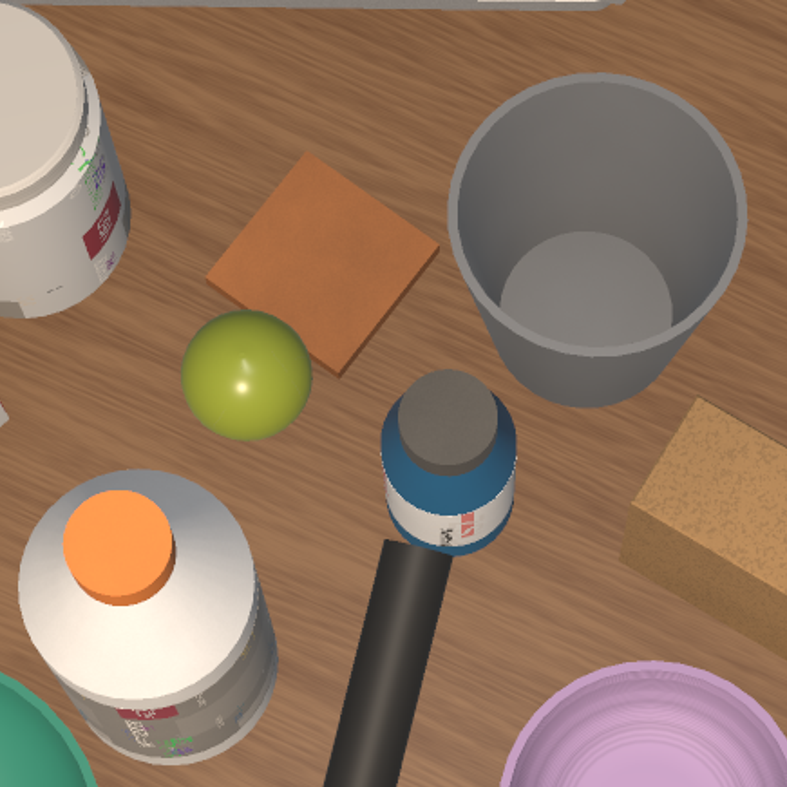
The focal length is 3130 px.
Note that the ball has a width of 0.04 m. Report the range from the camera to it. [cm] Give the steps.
Physical size ≈ 4.0 cm (your figure)
Edges: (181, 375), (312, 375)
Apparent size = 312 - 181 = 131 px
Distance from the camera = focal length × physical size / apparent size = 3130 × 4.0 / 131 = 95.6 cm
